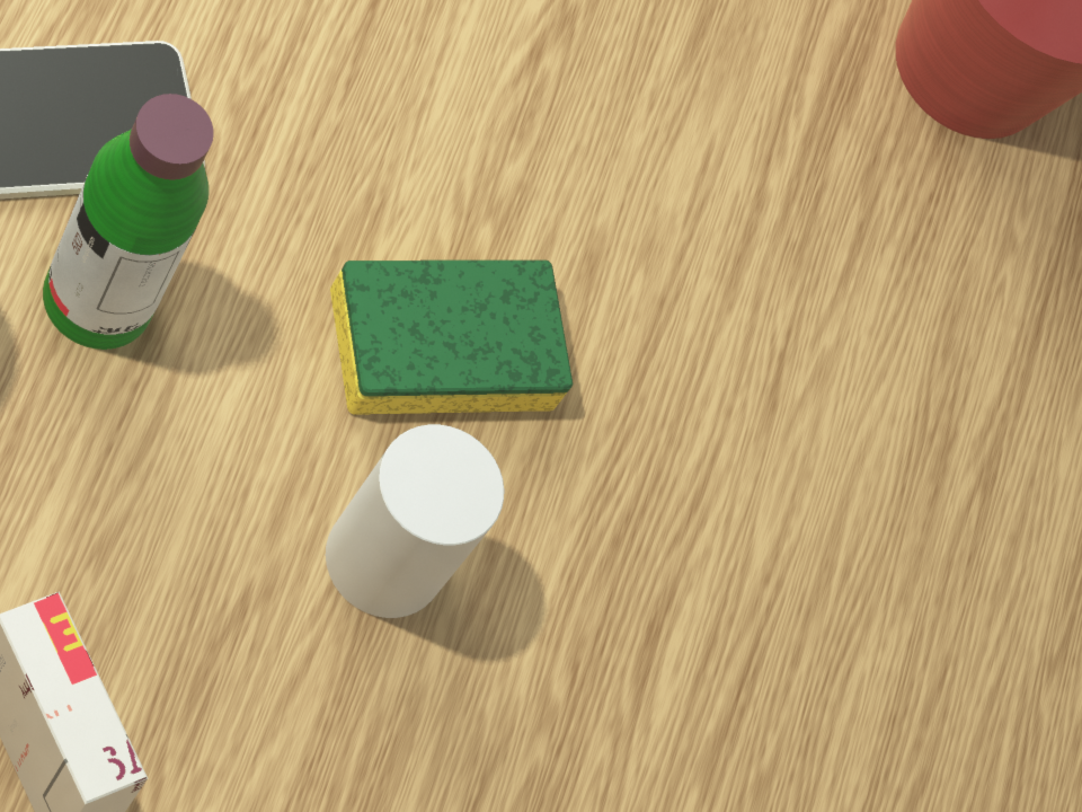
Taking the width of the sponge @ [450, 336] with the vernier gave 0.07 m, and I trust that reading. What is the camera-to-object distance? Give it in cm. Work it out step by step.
Physical span ≈ 7.0 cm (as stated)
Edges: (450, 261), (451, 412)
Span in the image = √((451 - 450)² + (412 - 261)²) = 151 px
Focal length ≈ 3250 px
Distance from the camera = focal length · physical span / span in the image = 3250 · 7.0 / 151 = 150.7 cm
